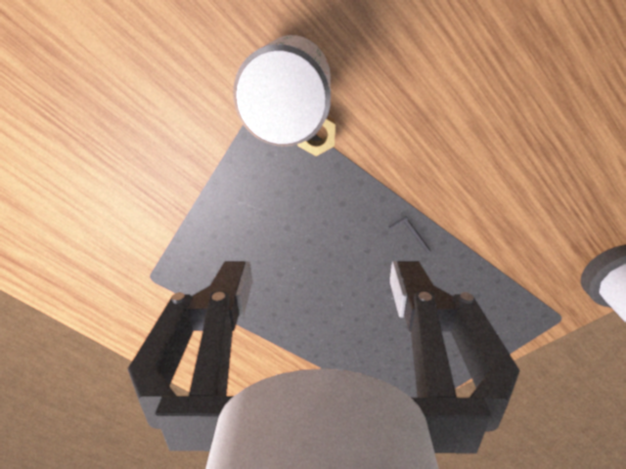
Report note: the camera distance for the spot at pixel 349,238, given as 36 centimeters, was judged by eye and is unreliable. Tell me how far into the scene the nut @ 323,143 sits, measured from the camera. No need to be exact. approximately 38 centimeters
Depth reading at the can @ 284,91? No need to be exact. approximately 27 centimeters
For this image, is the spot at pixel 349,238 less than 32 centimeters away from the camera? no
